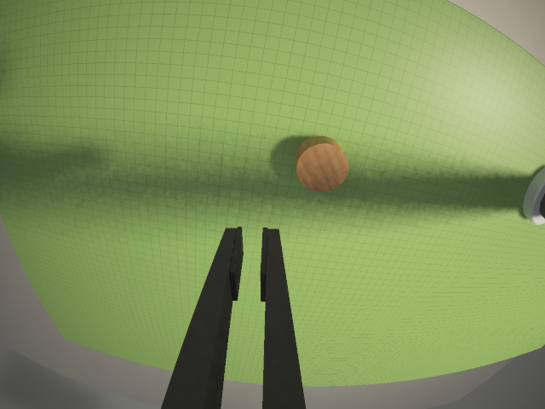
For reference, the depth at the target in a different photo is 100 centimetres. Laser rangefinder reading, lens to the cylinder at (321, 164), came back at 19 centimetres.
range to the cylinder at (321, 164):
19 centimetres
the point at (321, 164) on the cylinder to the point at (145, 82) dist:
14 centimetres
